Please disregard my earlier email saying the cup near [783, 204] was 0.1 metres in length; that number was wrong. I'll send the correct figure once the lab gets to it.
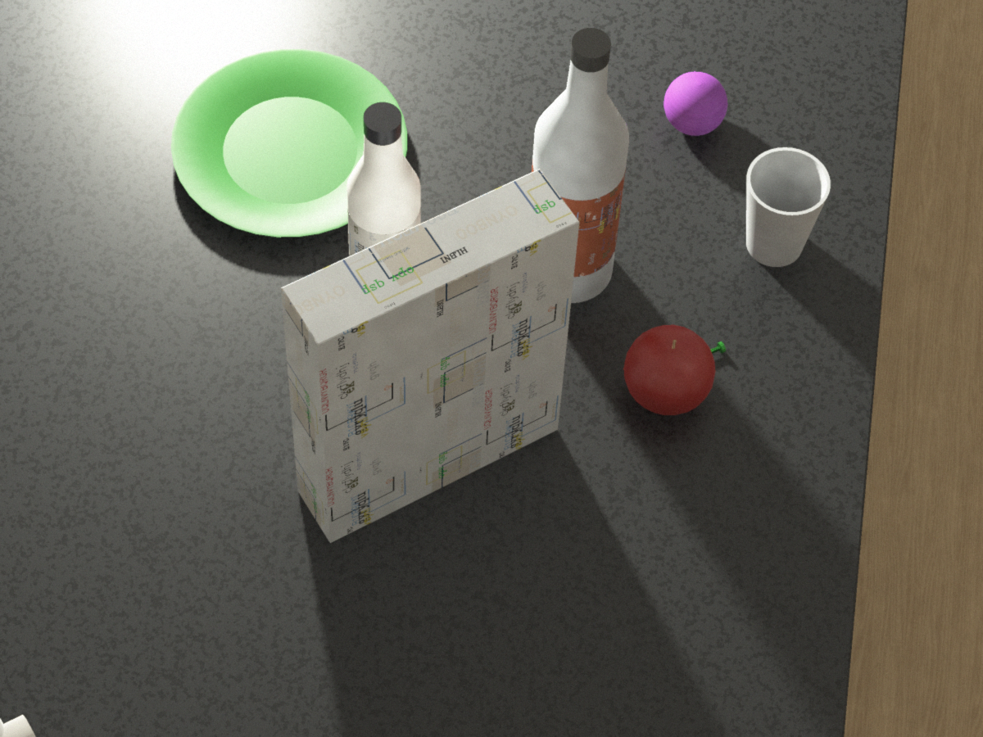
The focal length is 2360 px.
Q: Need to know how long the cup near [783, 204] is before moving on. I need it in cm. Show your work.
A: Depth ≈ 202.4 cm
Opposite edges: (788, 147), (788, 264)
Size in pixels = 264 − 147 = 117 px
True size = depth × size in pixels / focal length = 202.4 × 117 / 2360 = 10.0 cm
